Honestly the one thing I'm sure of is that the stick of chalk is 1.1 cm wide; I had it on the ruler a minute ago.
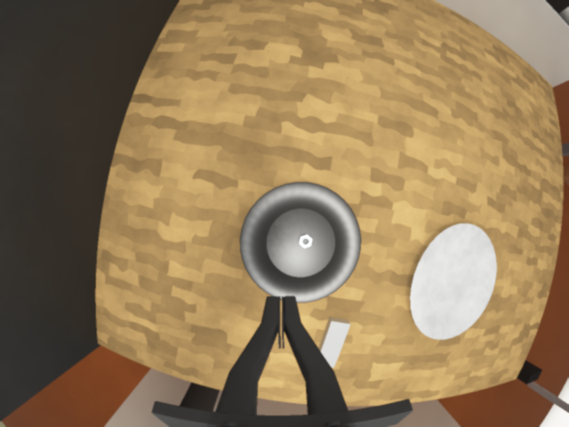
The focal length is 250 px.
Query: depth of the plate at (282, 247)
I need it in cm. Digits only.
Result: 42.5
